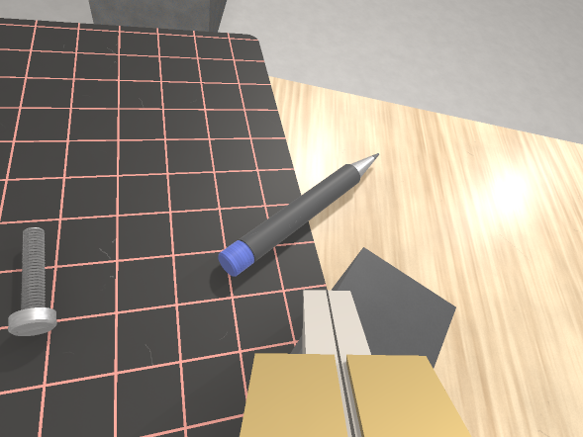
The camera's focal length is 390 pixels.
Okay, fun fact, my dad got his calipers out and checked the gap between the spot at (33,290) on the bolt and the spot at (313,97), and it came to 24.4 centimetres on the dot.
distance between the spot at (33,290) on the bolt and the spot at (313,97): 24.4 centimetres
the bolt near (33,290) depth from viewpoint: 19 centimetres
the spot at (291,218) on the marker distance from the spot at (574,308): 20.8 centimetres
